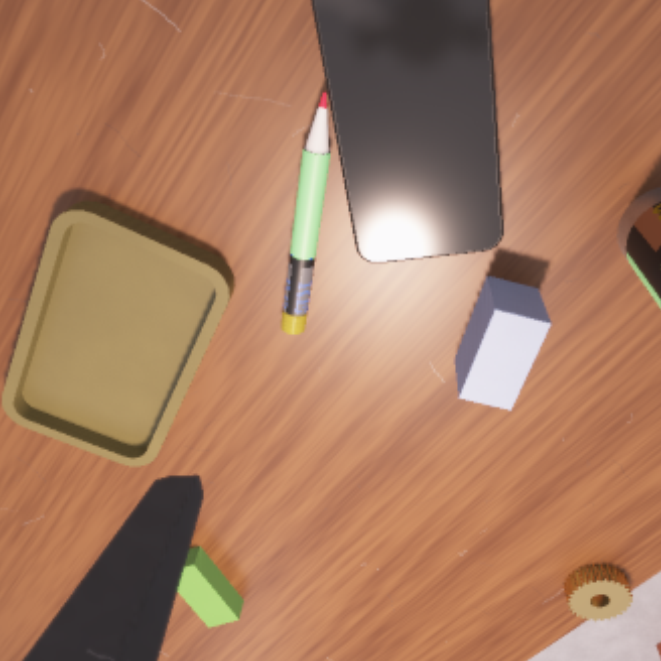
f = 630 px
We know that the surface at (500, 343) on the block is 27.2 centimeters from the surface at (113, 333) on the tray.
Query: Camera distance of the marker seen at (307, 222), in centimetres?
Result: about 38.7 centimeters
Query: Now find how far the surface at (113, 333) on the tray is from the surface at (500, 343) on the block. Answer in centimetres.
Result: 27.2 centimeters
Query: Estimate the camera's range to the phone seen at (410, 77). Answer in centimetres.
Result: about 33.9 centimeters
